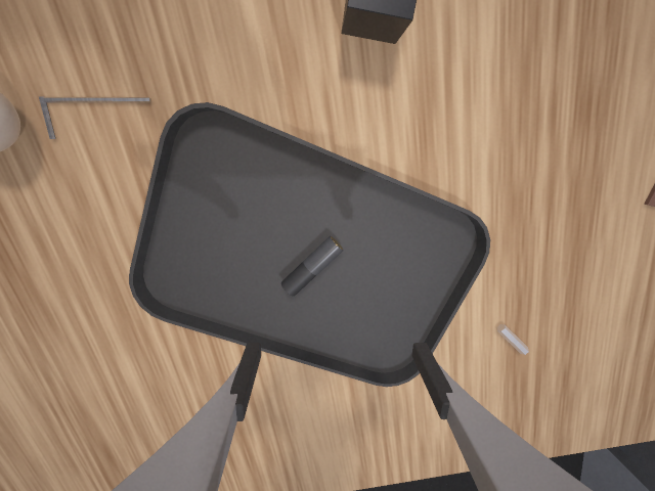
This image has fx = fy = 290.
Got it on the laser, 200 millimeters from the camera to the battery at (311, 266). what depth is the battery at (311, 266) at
200 millimeters.
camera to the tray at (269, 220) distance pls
Roughly 203 millimeters.
